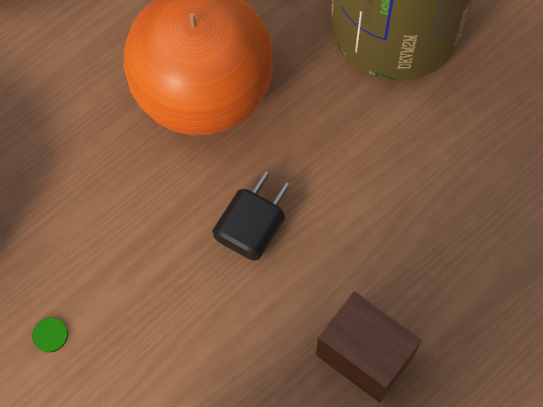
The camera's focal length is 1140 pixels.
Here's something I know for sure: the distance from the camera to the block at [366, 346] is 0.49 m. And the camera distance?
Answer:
0.49 m
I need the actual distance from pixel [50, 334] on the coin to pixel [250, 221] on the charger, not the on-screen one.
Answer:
0.106 m
